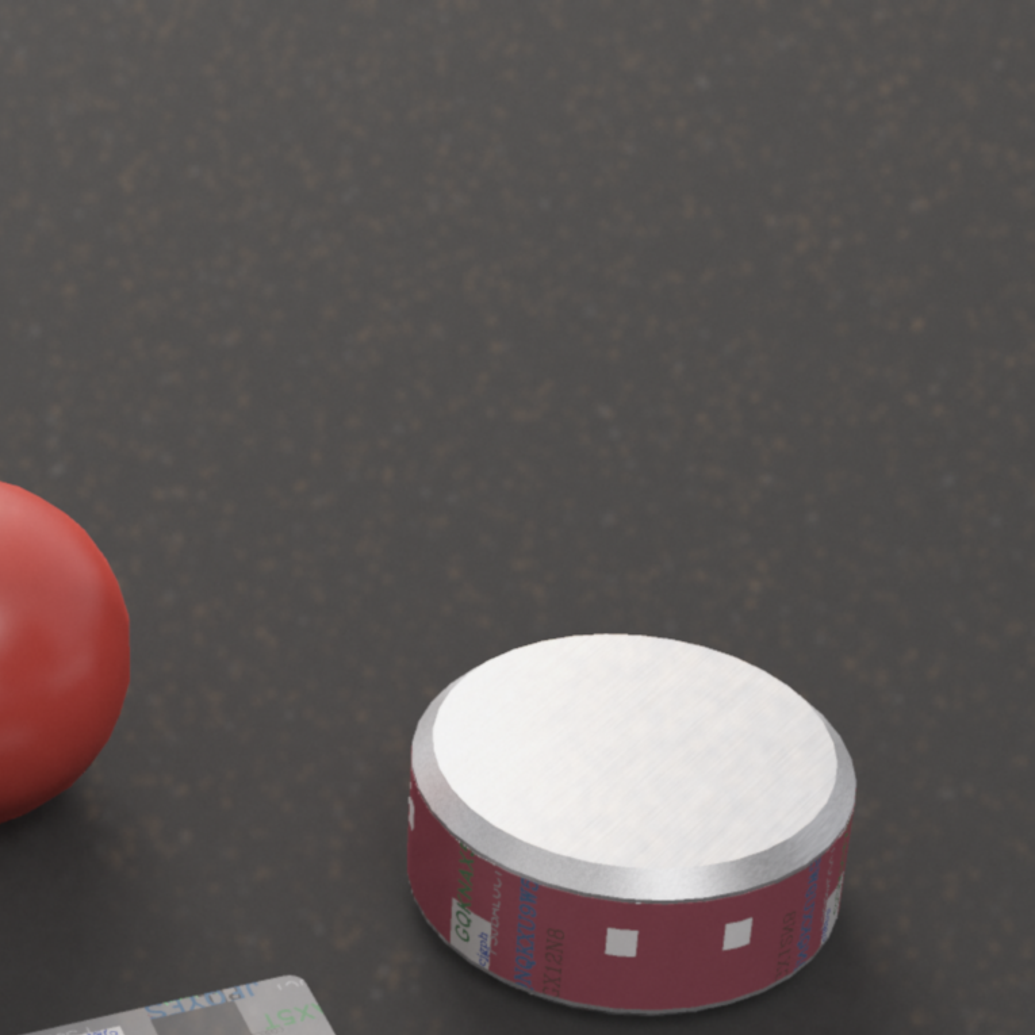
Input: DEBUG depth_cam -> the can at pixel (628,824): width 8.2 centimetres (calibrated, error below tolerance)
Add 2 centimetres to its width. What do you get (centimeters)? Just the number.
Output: 10.2
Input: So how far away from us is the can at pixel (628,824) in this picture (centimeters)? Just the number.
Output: 53.8
